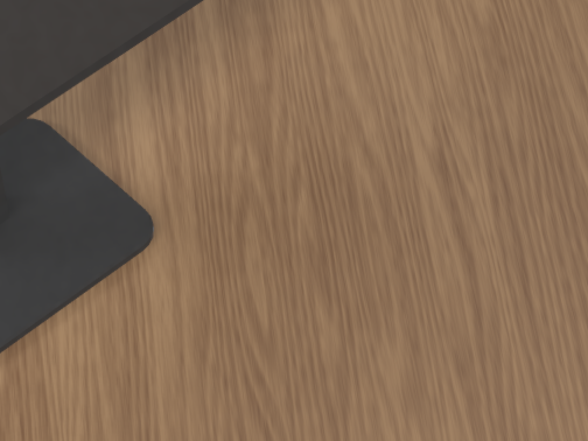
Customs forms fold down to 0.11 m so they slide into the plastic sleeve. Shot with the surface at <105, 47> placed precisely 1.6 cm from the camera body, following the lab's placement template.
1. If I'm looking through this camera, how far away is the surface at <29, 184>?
roughly 1.71 m
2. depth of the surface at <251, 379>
roughly 1.61 m
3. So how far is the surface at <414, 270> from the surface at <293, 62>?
roughly 0.23 m
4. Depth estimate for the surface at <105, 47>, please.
About 1.63 m, going by the photo. Is 1.6 cm a typo?
